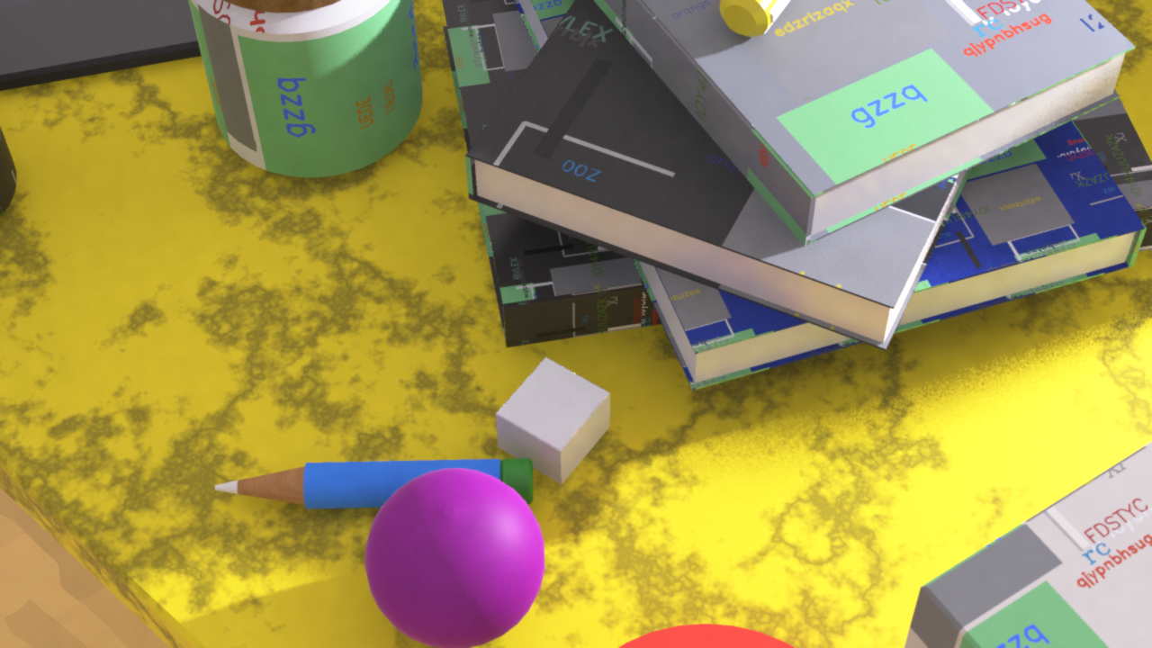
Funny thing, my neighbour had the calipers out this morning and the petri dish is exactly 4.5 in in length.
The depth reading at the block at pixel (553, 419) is 24.7 in.
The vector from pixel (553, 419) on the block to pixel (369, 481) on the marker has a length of 2.6 in.
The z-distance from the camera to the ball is 21.9 in.
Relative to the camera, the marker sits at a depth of 24.4 in.
